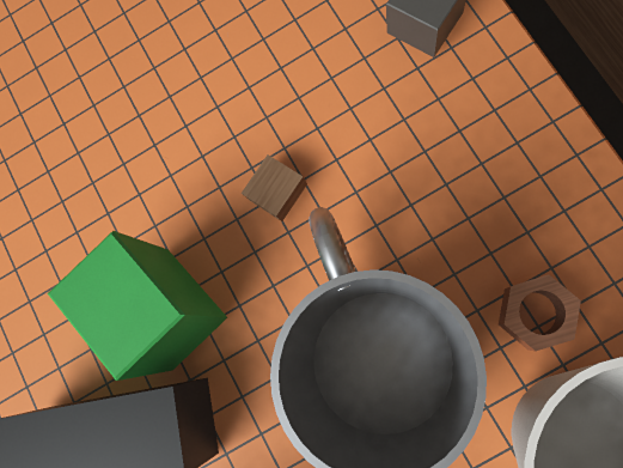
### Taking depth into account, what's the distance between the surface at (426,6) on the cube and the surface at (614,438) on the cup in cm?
22.9

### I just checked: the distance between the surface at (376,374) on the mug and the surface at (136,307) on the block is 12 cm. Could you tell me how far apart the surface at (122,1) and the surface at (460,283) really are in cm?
25.6

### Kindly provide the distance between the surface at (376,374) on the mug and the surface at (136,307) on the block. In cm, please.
12

